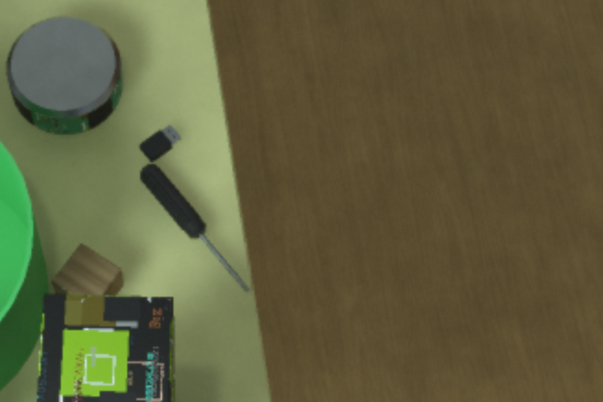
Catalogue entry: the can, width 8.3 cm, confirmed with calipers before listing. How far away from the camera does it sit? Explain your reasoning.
Physical size = 8.3 cm (your figure)
Endpoints: (8, 75), (120, 75)
Apparent size = 120 - 8 = 112 px
Focal length ≈ 1130 px
Distance from the camera = focal length × physical size / apparent size = 1130 × 8.3 / 112 = 83.7 cm
